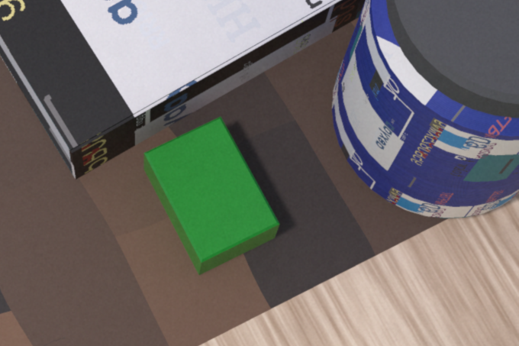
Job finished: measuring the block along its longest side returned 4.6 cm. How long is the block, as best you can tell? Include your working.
Physical span ≈ 4.6 cm (your figure)
There's nothing to calculate: the length is 4.6 cm.
